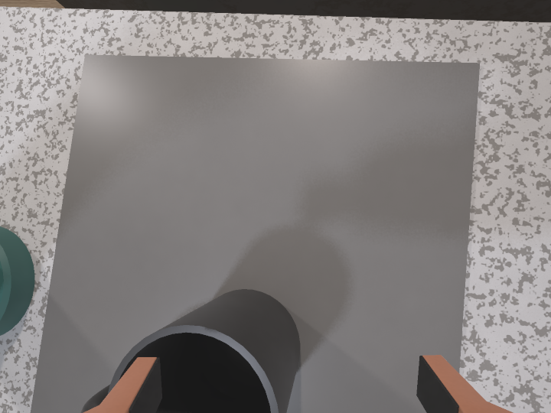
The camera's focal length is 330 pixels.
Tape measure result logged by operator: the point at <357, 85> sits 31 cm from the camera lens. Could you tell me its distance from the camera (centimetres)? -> 31 cm
